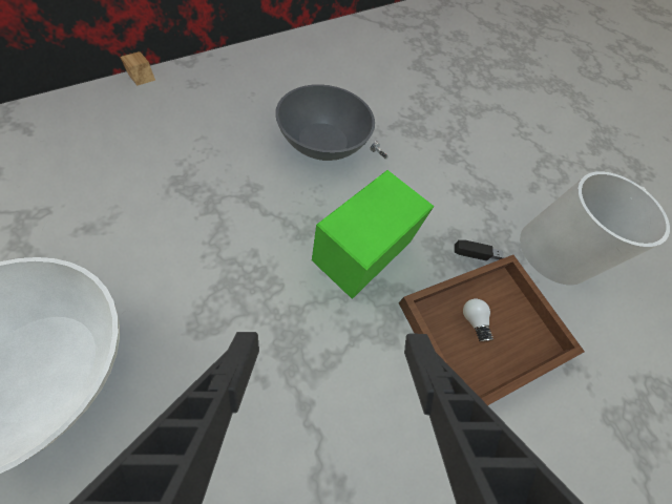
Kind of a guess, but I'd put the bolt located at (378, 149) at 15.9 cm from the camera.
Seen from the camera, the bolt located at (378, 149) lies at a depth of 35.6 cm.
